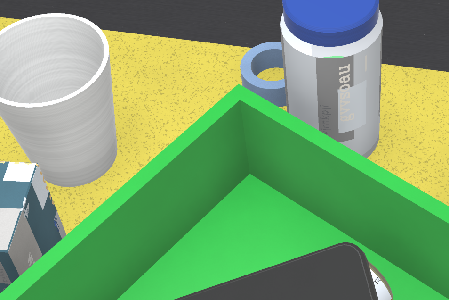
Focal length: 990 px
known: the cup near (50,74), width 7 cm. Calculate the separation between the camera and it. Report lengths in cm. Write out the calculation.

Actual span ≈ 7.0 cm (your figure)
Endpoints: (10, 130), (109, 64)
Span in the image = √((109 - 10)² + (130 - 64)²) = 119 px
Depth = focal length × actual span / span in the image = 990 × 7.0 / 119 = 58.2 cm
